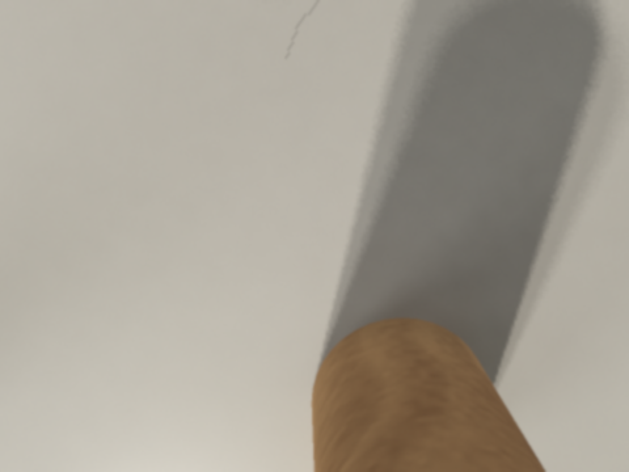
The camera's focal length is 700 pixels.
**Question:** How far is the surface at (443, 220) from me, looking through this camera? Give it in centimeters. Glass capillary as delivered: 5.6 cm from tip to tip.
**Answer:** 9.8 cm

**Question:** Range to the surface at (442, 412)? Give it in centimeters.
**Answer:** 7.3 cm

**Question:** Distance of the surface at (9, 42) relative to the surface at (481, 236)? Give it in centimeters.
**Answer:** 6.8 cm

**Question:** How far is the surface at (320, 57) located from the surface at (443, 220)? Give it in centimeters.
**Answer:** 2.8 cm

